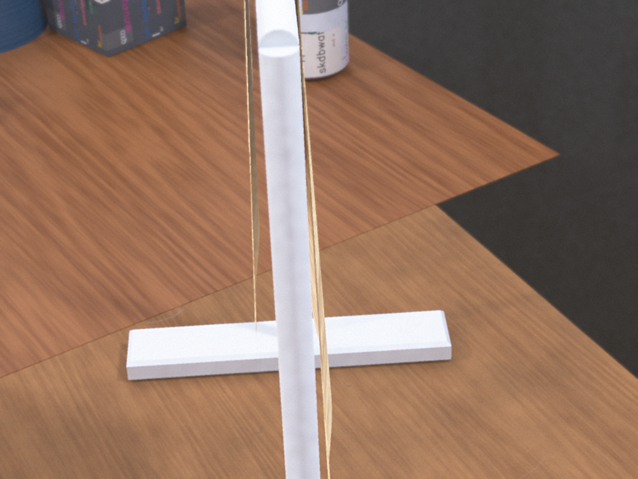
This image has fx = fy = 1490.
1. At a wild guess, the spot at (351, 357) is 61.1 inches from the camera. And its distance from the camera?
28.9 inches
